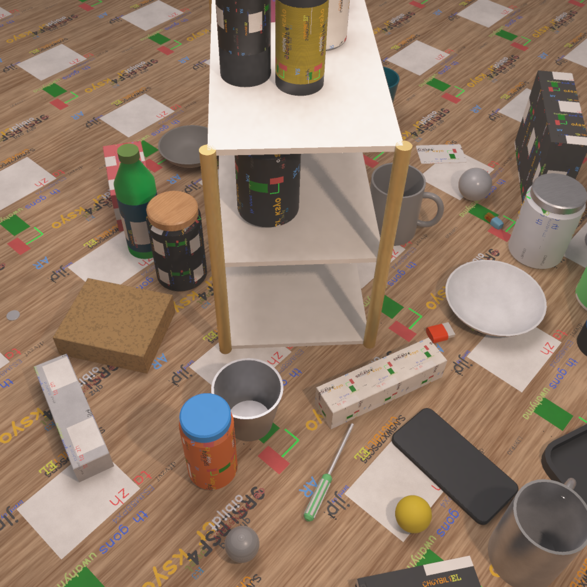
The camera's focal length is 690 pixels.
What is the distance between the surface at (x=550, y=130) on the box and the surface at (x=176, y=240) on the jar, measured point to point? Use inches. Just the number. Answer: 24
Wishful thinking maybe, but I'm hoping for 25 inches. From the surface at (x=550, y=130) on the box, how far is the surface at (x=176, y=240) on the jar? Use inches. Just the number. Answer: 24
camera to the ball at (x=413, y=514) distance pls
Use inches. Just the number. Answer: 31
